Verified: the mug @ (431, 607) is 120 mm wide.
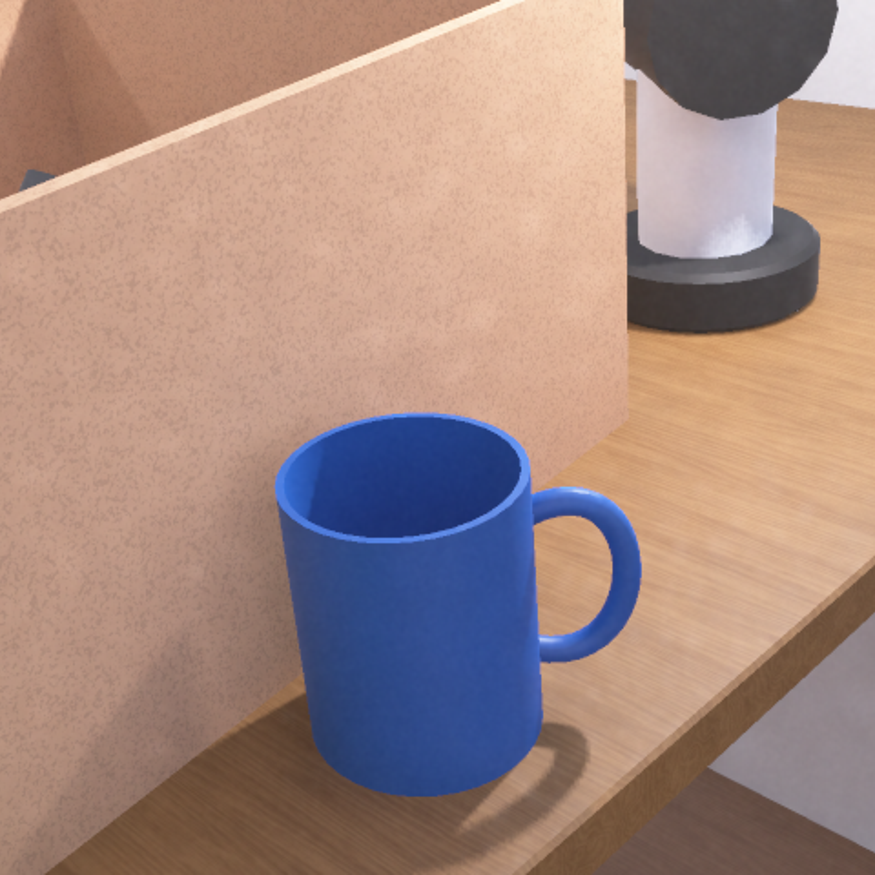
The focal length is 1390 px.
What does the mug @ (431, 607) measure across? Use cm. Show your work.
Physical size = 12.0 cm (from the question)
No estimate is needed, so the answer is 12.0 cm.
